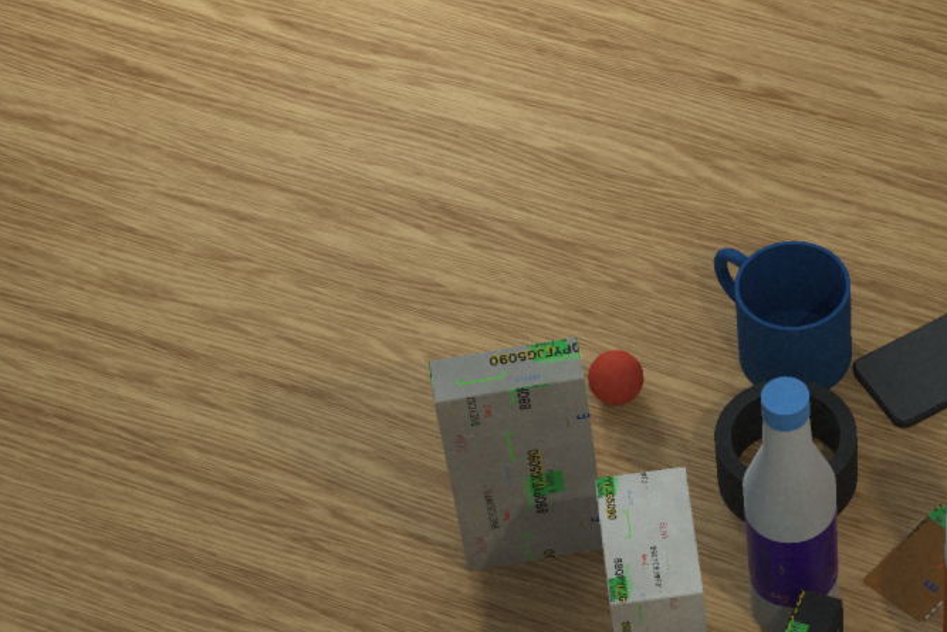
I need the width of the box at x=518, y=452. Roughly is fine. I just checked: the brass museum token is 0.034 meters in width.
about 0.1 meters
